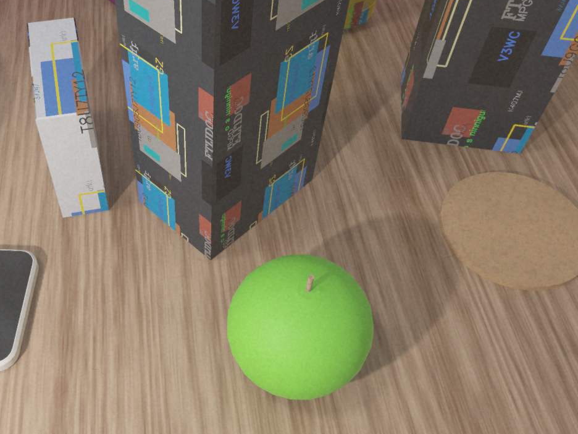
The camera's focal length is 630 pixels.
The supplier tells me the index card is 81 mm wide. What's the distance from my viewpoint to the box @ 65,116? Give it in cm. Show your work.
Real size ≈ 2.9 cm
Endpoints: (35, 122), (92, 112)
Apparent size = sqrt((92 - 35)^2 + (122 - 112)^2) = 58 px
Depth = focal length * real size / apparent size = 630 * 2.9 / 58 = 31.5 cm
